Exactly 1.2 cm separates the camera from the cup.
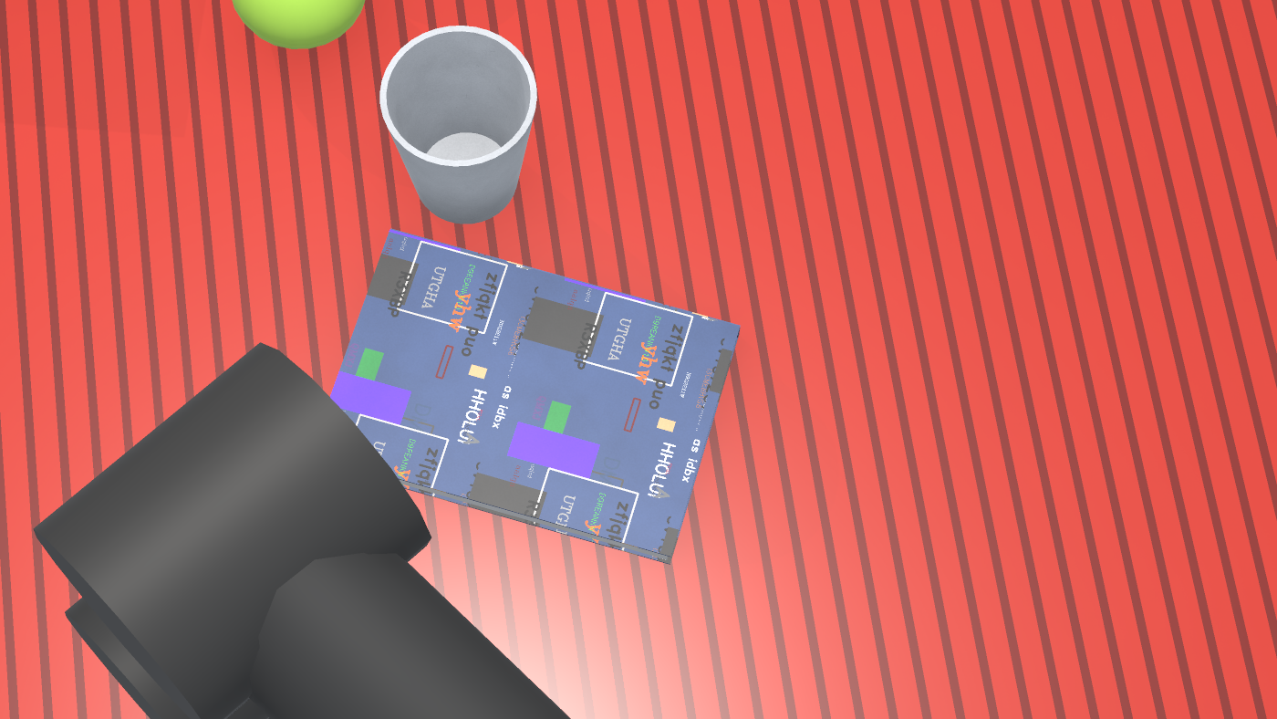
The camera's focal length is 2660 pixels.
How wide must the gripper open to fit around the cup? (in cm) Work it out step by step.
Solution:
1.2 cm can't be right, so I'll go by the picture.
Distance from the camera ≈ 122.1 cm
Edges: (398, 152), (535, 90)
Apparent size = √((535 − 398)² + (152 − 90)²) = 150 px
Real size = distance from the camera × apparent size / focal length = 122.1 × 150 / 2660 = 6.9 cm
